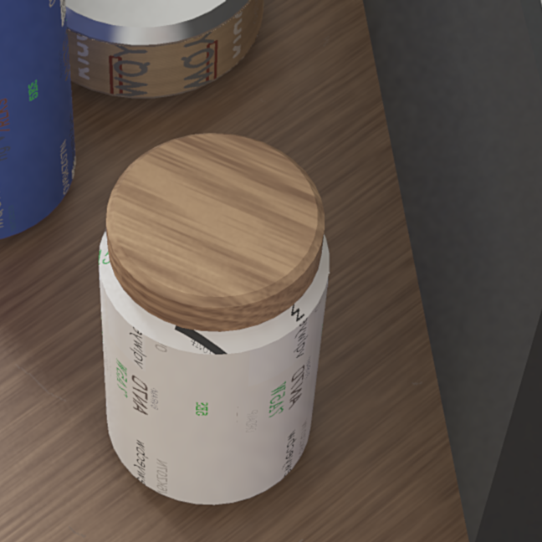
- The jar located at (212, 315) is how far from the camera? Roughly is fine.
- 50 cm
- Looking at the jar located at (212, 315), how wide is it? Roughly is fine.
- 6 cm
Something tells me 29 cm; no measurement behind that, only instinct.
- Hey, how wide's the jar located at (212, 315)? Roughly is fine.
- 6 cm
